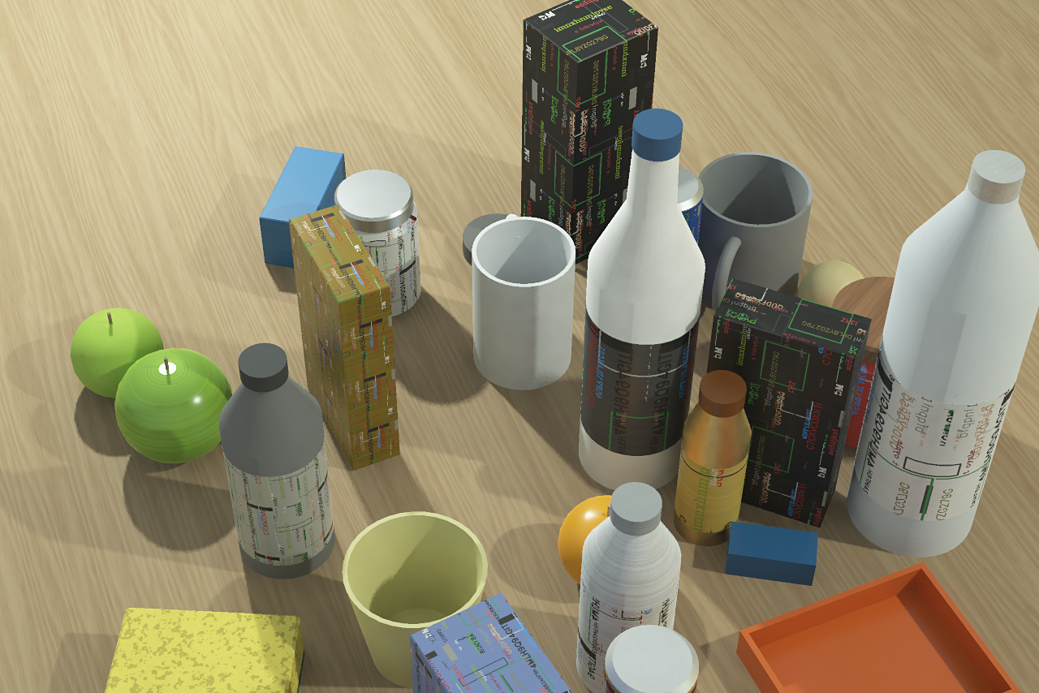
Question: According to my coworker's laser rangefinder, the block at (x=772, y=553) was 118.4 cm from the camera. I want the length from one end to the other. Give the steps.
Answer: Distance from the camera = 118.4 cm (from the question)
Edges: (728, 547), (816, 559)
Apparent span = √((816 − 728)² + (559 − 547)²) = 89 px
Focal length ≈ 1760 px
Physical span = distance from the camera × apparent span / focal length = 118.4 × 89 / 1760 = 6.0 cm
